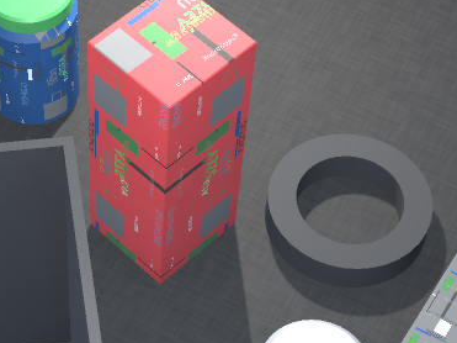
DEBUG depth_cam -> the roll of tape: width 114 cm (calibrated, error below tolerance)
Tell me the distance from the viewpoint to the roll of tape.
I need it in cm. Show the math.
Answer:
114 cm can't be right, so I'll go by the picture.
Real size ≈ 11.4 cm
Edges: (268, 194), (428, 226)
Size in the image = √((428 − 268)² + (226 − 194)²) = 163 px
Focal length ≈ 1560 px
Depth = focal length × real size / size in the image = 1560 × 11.4 / 163 = 109.1 cm
